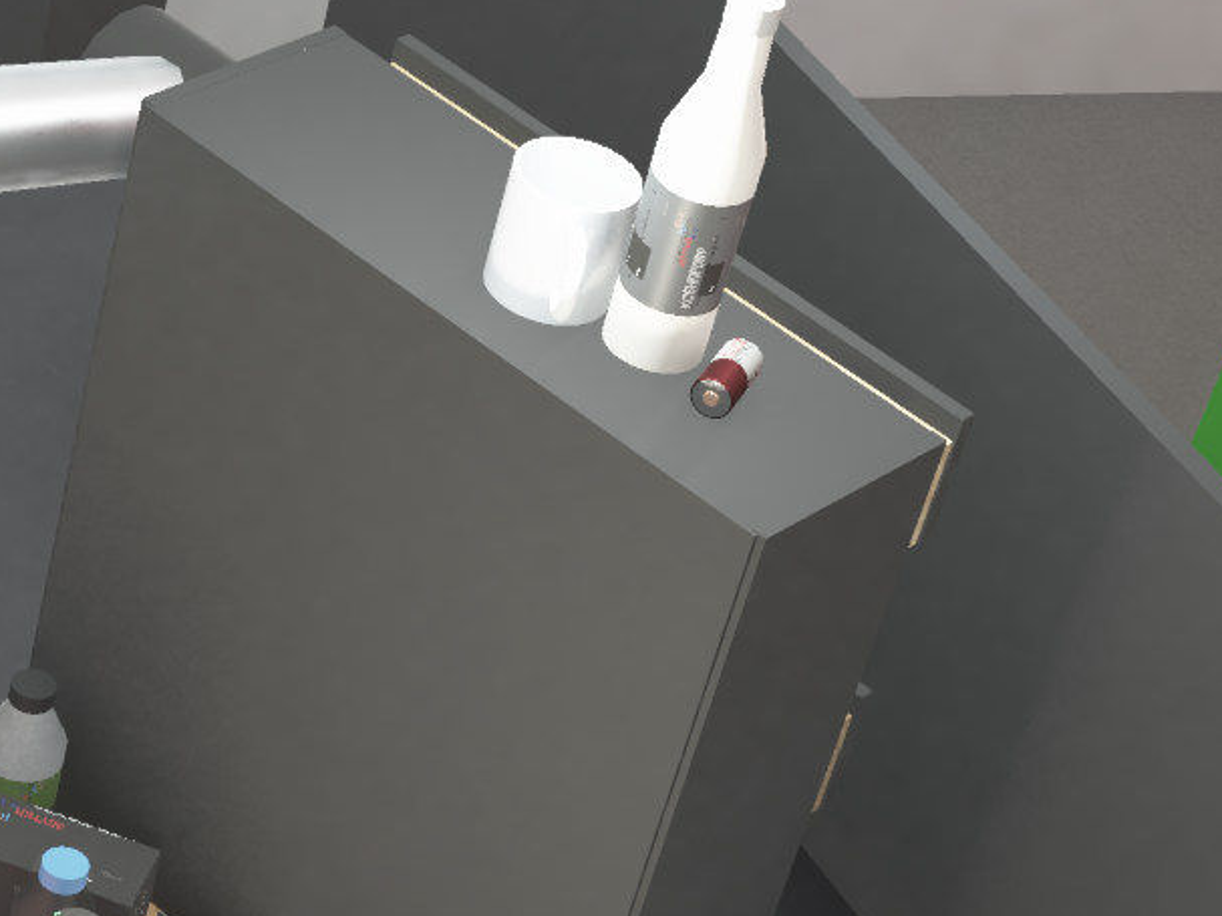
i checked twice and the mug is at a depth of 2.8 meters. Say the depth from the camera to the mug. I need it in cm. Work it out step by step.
Depth ~ 280.0 cm, as given
Answer: 280.0 cm
